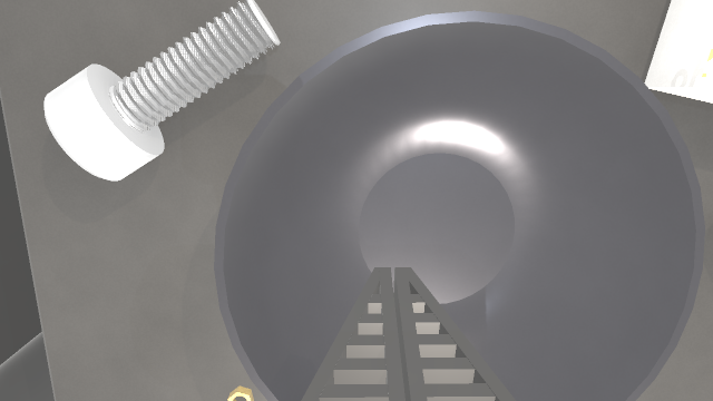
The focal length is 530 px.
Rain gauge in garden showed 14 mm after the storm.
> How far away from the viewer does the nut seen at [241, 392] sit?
230 mm
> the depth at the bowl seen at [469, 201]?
215 mm
